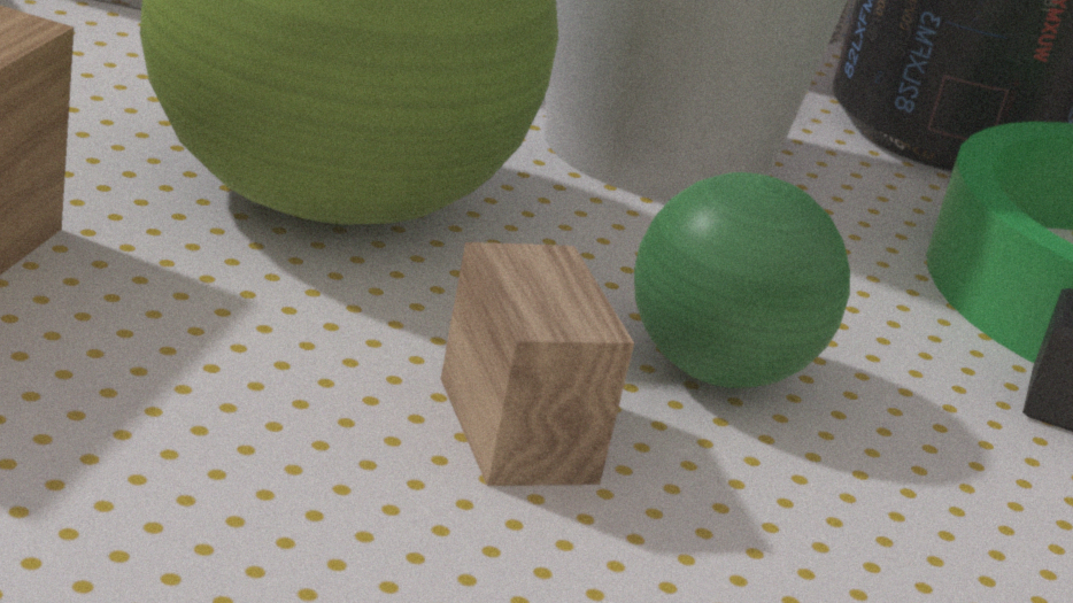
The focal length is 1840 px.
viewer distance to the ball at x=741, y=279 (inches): 12.7
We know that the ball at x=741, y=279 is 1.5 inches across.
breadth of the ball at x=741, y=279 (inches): 1.5
